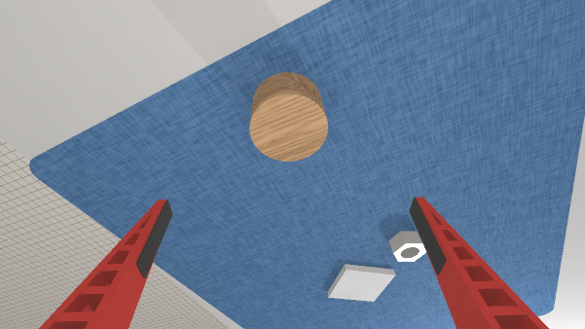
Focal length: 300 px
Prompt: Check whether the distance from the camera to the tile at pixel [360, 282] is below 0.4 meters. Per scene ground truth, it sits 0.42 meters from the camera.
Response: No

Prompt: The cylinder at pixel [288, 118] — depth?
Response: 0.22 meters

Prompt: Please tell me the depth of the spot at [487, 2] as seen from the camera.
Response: 0.21 meters

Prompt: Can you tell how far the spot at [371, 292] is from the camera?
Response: 0.44 meters

